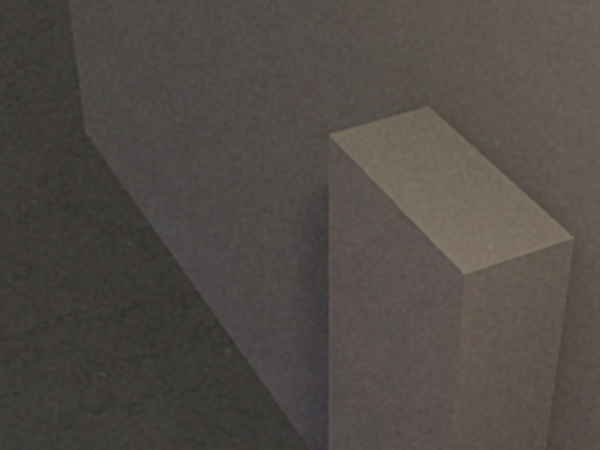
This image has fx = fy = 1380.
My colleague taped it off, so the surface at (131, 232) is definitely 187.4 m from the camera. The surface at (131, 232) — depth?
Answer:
187.4 m can't be right. It looks like about 187.4 centimeters.
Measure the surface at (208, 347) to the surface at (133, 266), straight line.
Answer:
They're about 19.6 centimeters apart.
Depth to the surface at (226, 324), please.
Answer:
The depth is 49.6 centimeters.
